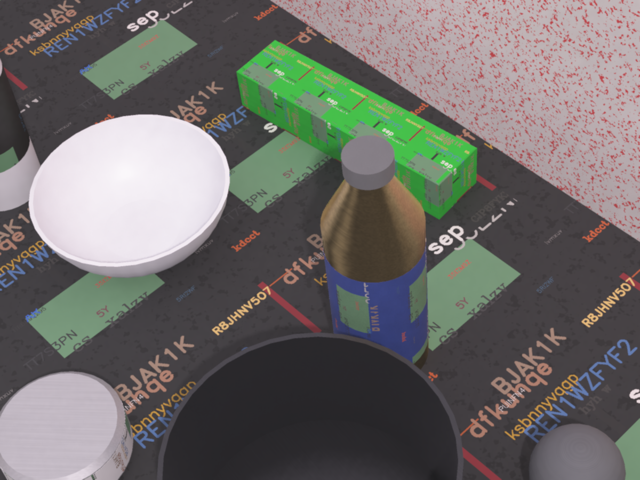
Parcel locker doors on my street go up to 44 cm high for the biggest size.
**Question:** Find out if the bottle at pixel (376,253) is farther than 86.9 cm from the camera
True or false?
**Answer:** false

